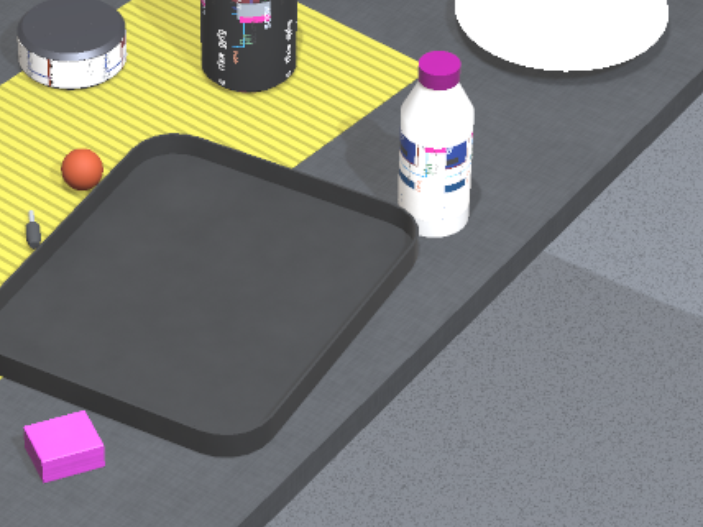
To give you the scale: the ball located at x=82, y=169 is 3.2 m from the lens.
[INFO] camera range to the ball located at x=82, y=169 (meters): 3.2
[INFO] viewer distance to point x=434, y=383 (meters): 4.83
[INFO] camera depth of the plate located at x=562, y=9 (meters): 3.47
